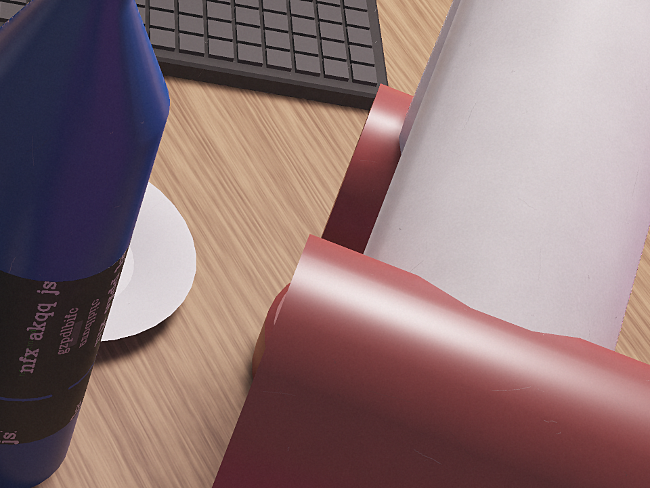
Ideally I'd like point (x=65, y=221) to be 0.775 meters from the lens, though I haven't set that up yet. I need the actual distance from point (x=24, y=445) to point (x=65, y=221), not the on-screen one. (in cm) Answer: Around 15.5 cm.
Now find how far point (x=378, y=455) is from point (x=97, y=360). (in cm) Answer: Looks like 57.5 cm.
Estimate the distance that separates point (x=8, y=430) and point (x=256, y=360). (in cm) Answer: 17.5 cm or so.
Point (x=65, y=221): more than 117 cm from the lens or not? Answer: nope
